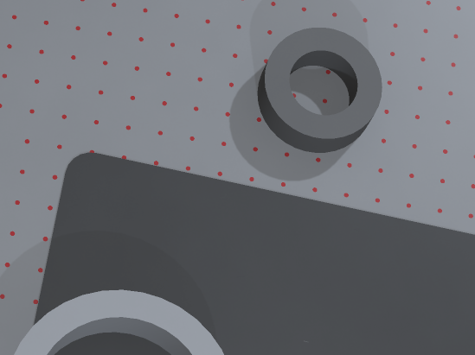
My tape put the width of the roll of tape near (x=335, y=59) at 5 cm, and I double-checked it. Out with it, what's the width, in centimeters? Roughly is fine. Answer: 5 cm wide.
